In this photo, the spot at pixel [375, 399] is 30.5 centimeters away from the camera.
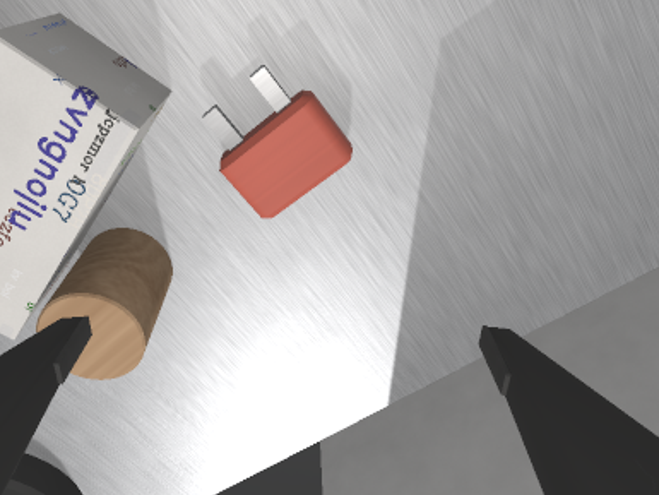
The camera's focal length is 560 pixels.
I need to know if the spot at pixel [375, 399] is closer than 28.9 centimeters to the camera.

No.

